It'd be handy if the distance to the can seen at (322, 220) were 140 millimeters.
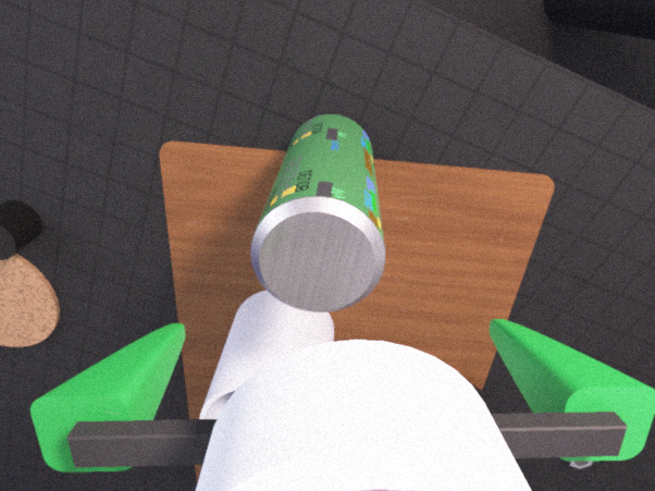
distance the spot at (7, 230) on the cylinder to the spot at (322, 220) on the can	248 millimeters
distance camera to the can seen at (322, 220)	163 millimeters
